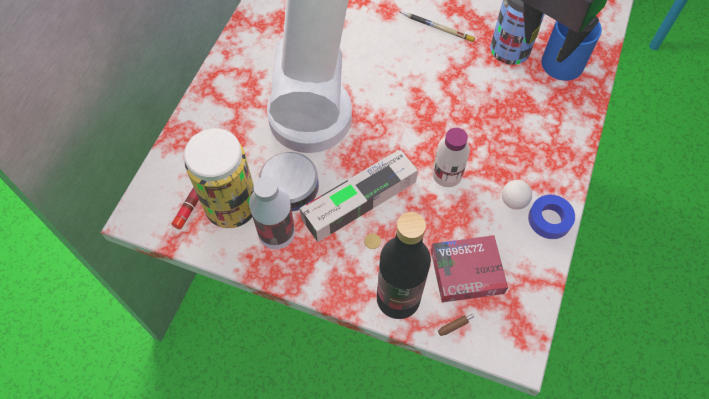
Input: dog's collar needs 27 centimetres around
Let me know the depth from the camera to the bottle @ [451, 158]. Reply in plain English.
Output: The depth of the bottle @ [451, 158] is 91.8 centimetres.
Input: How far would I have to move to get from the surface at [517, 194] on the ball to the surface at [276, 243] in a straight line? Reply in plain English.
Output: Taking depth into account, the surface at [517, 194] on the ball and the surface at [276, 243] are 34.3 centimetres apart.
